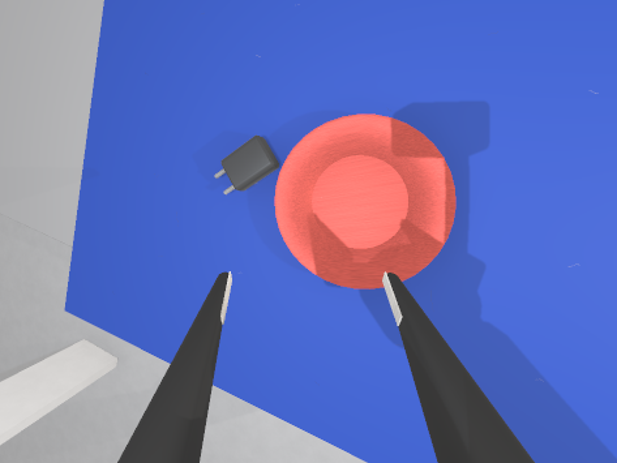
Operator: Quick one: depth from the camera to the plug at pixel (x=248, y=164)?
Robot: ~26.3 centimeters
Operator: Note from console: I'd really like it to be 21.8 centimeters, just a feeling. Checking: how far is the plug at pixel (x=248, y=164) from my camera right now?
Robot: ~26.3 centimeters
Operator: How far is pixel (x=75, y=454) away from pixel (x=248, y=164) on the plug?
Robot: ~211.3 centimeters
